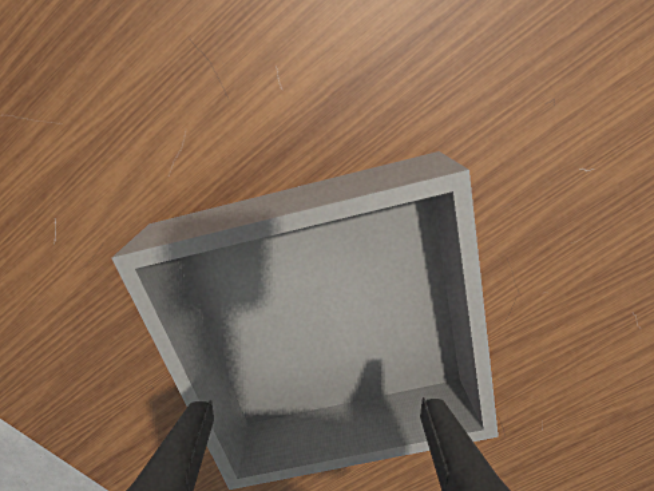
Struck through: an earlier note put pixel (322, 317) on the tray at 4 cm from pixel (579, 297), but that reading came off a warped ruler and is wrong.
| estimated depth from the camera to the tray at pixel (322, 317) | 19.9 cm. |
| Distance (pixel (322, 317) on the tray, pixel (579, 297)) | 13 cm. |
